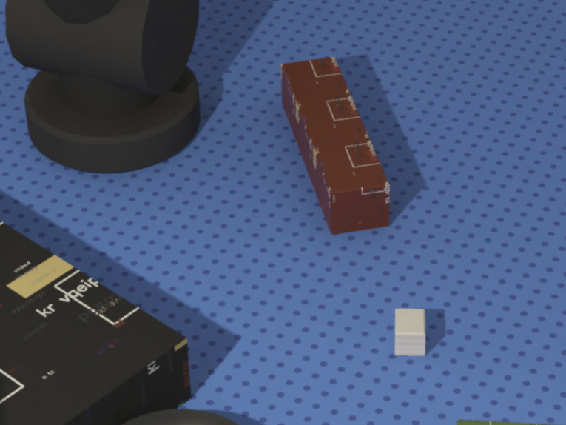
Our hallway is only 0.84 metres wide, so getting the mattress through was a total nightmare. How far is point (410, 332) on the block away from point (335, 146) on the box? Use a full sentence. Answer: Between point (410, 332) on the block and point (335, 146) on the box, the distance is 0.2 metres.
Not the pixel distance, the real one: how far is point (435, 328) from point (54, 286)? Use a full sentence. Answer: From point (435, 328) to point (54, 286) it is 0.27 metres.
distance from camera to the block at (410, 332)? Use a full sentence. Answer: The camera is separated from the block at (410, 332) by 1.28 metres.
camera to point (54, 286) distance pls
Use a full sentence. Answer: Relative to the camera, point (54, 286) sits at a depth of 1.27 metres.
